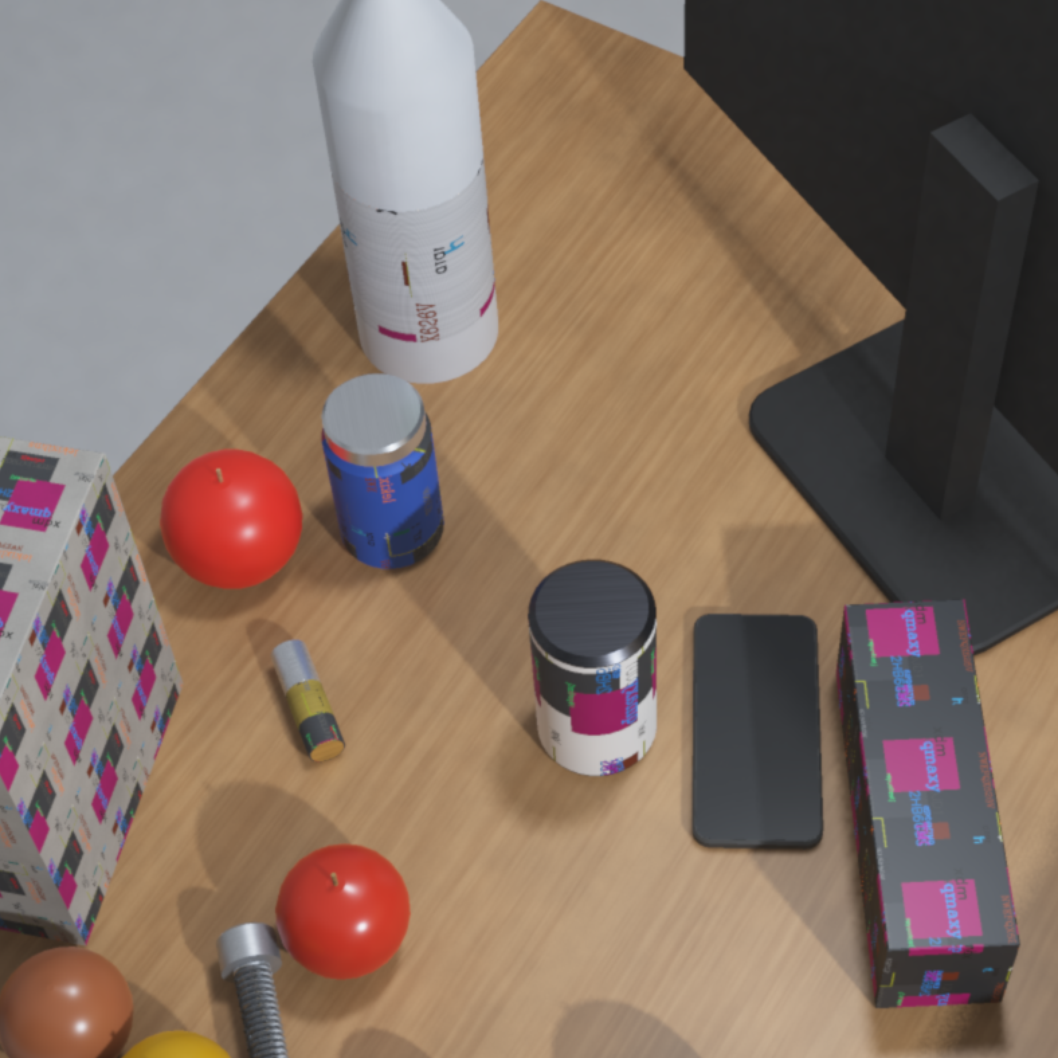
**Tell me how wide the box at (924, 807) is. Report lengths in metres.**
0.074 m

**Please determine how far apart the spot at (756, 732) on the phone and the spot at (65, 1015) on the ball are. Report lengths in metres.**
0.393 m

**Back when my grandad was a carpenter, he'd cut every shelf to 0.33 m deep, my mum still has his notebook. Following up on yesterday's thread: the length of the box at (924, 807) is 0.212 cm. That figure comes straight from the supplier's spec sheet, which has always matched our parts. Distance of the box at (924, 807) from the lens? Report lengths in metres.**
1.118 m

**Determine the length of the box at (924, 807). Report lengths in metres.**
Roughly 0.212 m. The 0.212 cm figure must have the wrong number or unit.

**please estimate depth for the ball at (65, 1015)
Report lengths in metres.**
1.07 m

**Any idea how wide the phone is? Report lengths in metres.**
0.069 m

